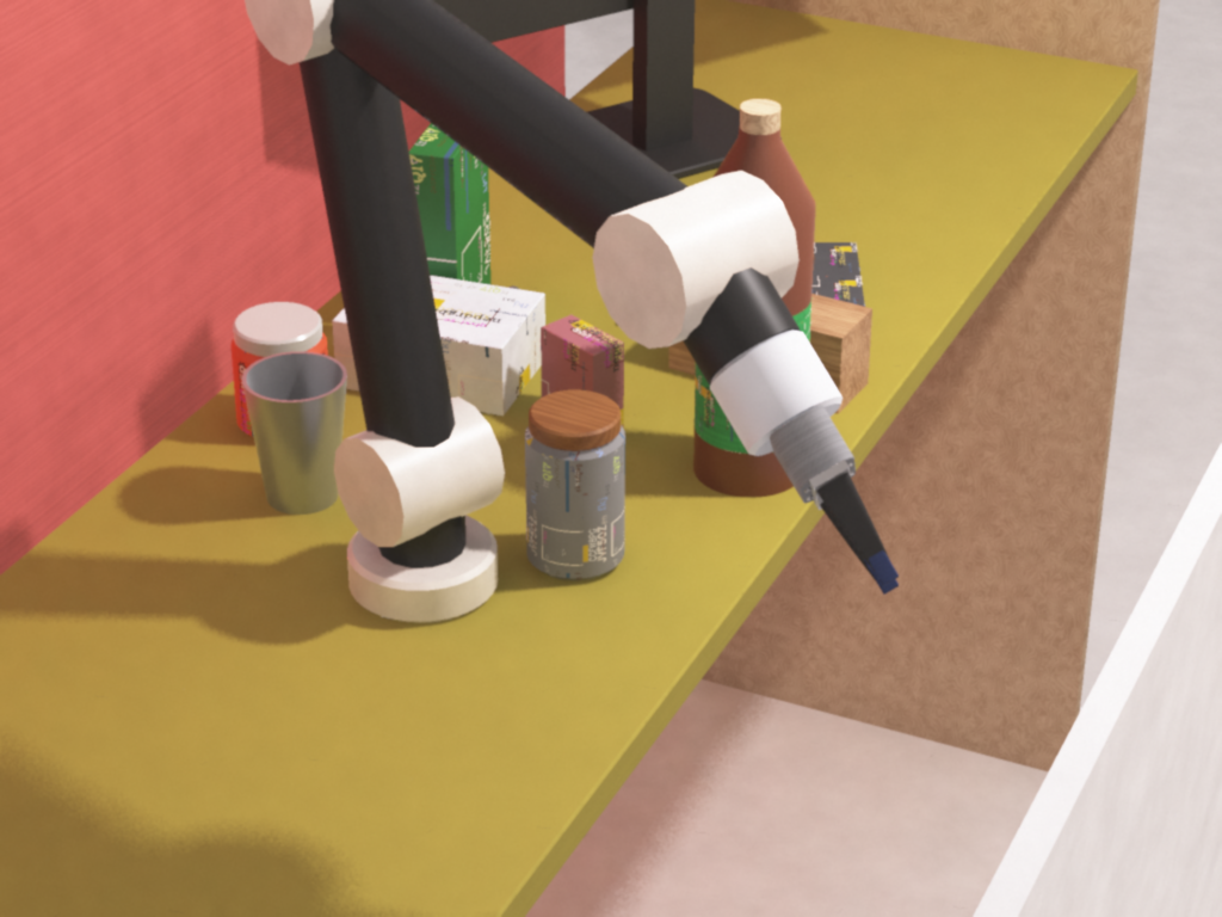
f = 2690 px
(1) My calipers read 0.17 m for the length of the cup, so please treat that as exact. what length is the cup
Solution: 0.17 m.
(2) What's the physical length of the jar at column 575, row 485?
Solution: 0.19 m.
